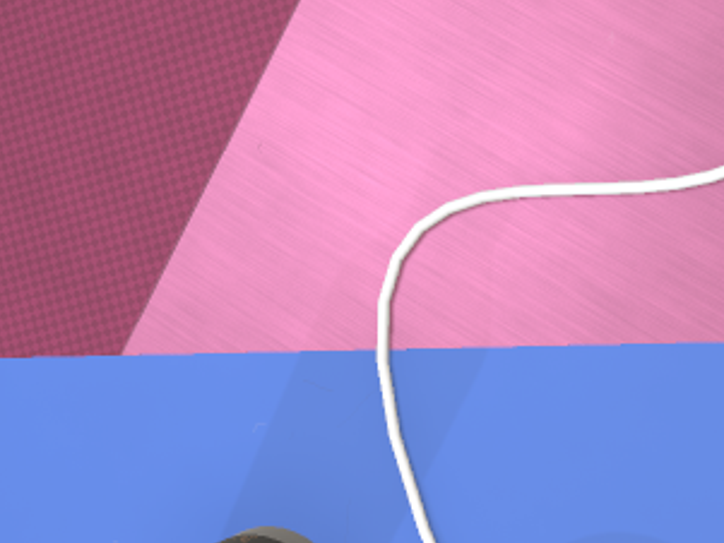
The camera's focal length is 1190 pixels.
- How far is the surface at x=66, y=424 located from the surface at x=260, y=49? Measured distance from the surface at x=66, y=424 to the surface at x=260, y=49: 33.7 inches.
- 33.7 inches
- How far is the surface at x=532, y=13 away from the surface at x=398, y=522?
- around 5.6 inches
